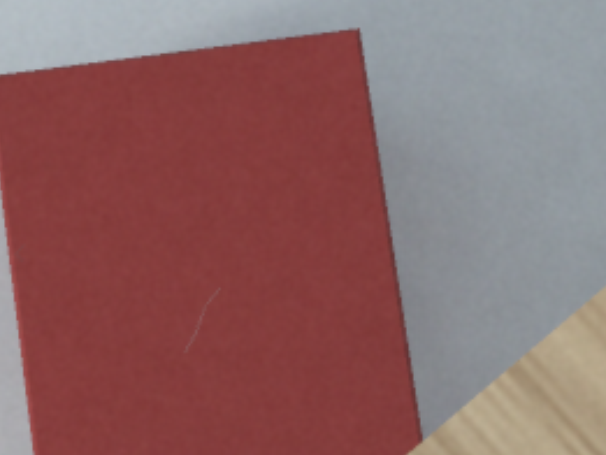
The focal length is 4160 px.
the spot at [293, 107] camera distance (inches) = 26.9
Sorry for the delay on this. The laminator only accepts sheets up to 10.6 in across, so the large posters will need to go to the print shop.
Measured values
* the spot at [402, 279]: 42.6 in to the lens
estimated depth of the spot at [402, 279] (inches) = 42.6
